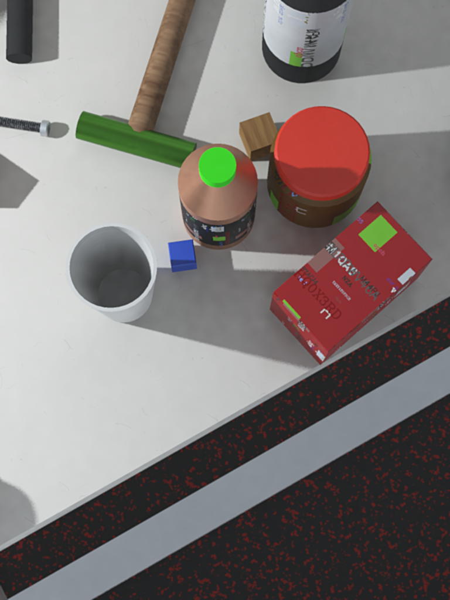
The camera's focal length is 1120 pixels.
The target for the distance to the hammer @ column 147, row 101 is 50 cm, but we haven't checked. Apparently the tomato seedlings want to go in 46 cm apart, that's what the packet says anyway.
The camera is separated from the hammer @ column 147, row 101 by 104 cm.
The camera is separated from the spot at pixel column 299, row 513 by 184 cm.
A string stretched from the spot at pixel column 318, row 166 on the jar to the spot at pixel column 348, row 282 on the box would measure 10 cm.
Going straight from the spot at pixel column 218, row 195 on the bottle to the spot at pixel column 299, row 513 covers 103 cm.
